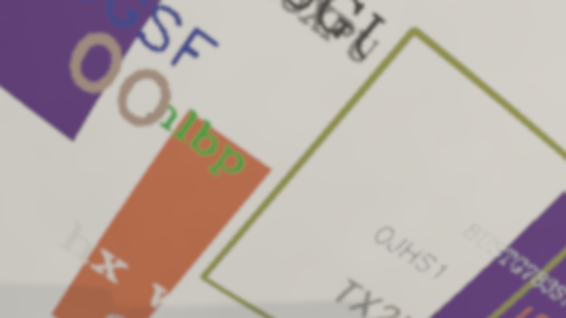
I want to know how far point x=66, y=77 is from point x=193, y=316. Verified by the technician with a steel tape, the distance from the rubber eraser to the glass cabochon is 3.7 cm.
5.1 cm.
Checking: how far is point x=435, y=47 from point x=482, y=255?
3.9 cm.
